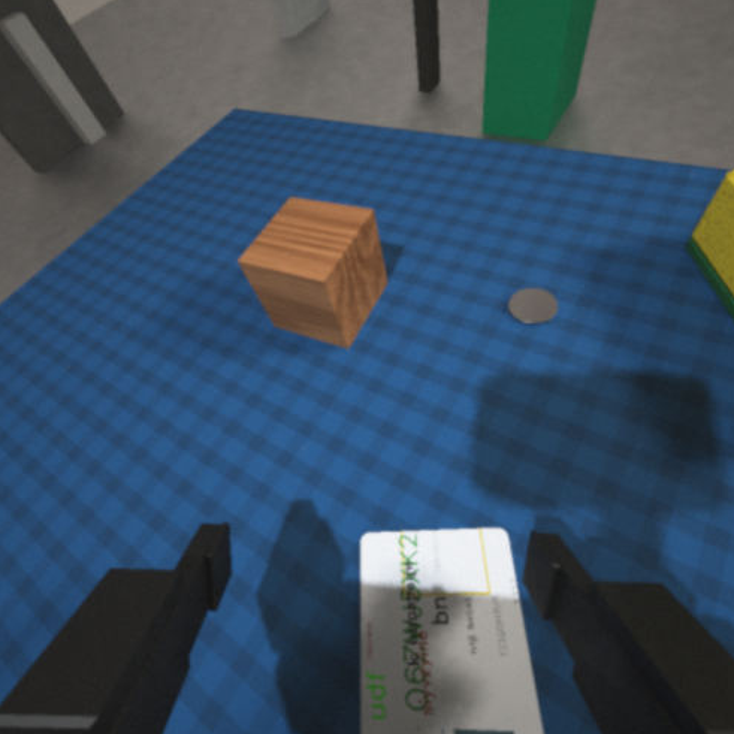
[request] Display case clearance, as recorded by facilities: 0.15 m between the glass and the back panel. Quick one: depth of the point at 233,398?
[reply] 0.207 m
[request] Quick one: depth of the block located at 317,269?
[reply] 0.177 m
